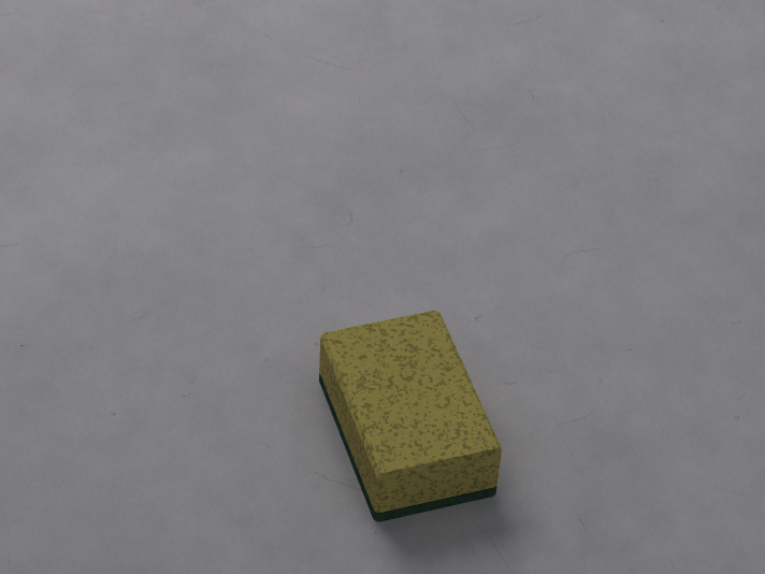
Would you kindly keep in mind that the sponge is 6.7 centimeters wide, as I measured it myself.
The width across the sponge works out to 6.7 centimeters.
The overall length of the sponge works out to 9.7 centimeters.
